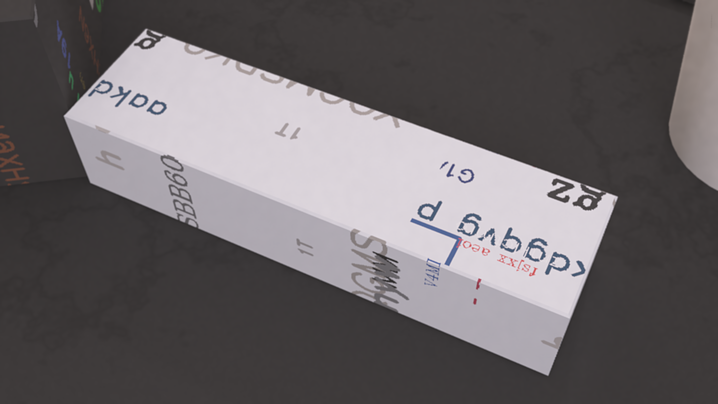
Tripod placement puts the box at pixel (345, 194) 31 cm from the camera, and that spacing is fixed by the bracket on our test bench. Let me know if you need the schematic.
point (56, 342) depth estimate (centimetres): 32
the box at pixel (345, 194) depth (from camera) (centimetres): 31
